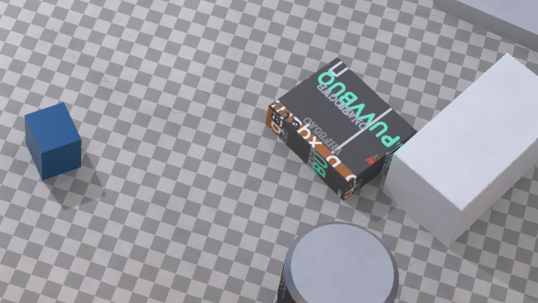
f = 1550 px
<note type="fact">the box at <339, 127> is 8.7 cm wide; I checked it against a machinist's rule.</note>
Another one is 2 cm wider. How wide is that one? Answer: 10.7 cm
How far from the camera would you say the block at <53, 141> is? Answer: 107.5 cm
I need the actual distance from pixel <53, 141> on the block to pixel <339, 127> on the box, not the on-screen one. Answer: 20.5 cm
